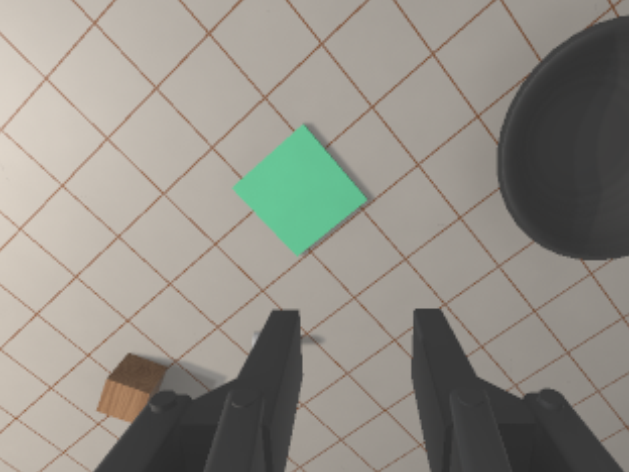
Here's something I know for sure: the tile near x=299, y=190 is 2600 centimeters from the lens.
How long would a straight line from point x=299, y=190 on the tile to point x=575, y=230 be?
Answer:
18.5 centimeters
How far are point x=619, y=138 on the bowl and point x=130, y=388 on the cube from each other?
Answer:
38 centimeters
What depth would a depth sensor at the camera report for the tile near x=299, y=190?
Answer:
I think there's been a mix-up: it looks like 29.5 centimeters, not 2600 centimeters.
